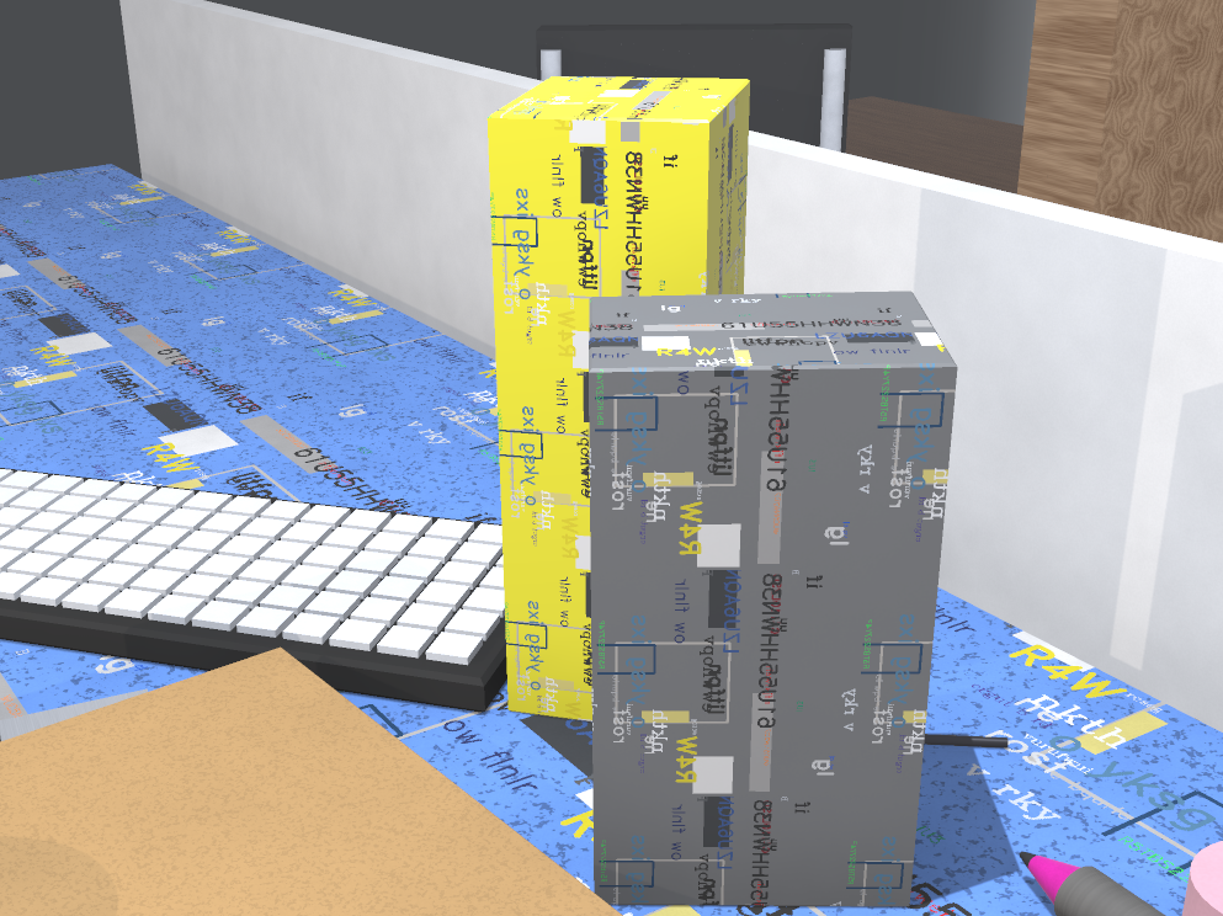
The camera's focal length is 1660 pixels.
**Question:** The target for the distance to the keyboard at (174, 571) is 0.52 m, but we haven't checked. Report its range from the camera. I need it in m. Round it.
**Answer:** 0.66

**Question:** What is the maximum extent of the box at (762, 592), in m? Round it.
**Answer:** 0.18

